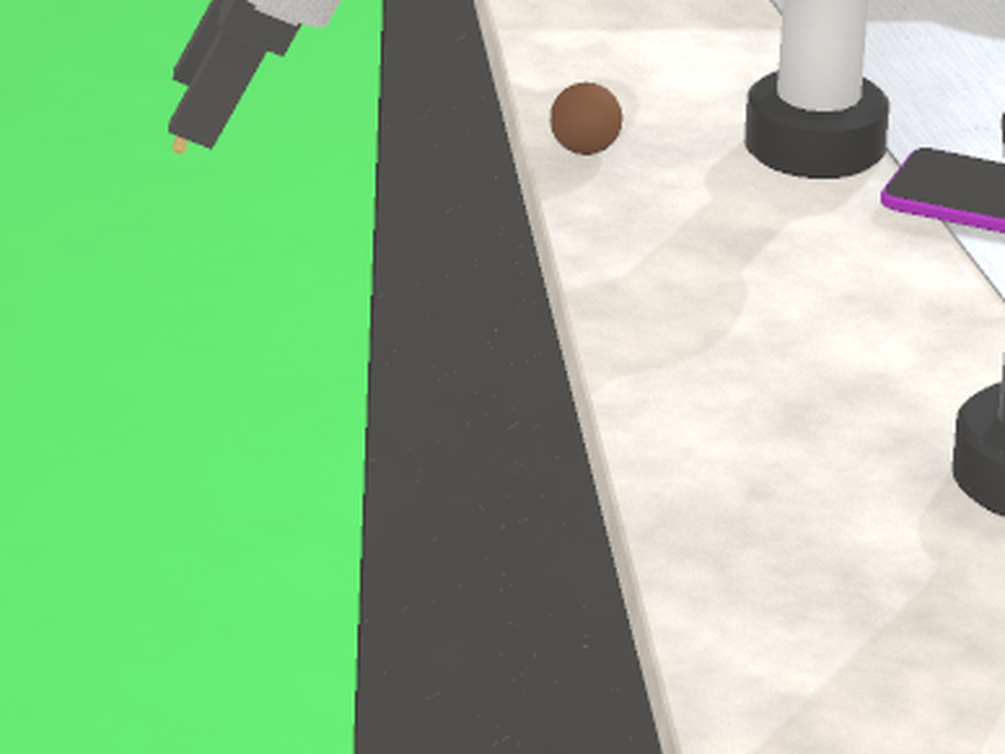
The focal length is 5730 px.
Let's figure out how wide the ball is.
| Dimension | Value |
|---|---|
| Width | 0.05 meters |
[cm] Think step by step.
Physical size ~ 5.0 cm (your figure)
So the width is 5.0 cm.
